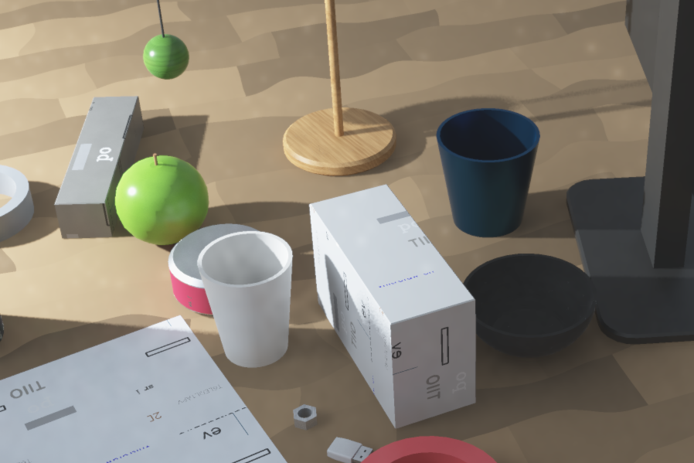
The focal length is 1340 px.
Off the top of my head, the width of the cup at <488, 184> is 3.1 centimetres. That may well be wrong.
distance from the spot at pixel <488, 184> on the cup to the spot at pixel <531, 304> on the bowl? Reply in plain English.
It's about 11 centimetres.

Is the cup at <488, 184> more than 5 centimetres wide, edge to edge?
Yes

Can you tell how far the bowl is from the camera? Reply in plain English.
105.9 centimetres, roughly.

